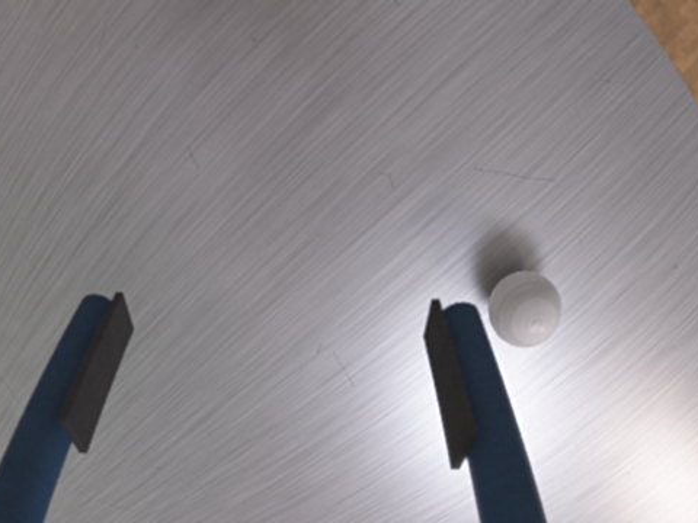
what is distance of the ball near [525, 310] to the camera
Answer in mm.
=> 192
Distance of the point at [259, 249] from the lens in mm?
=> 225
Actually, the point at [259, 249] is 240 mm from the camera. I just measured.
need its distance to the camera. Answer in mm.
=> 240
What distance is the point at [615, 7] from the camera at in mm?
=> 196
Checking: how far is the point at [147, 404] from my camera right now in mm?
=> 272
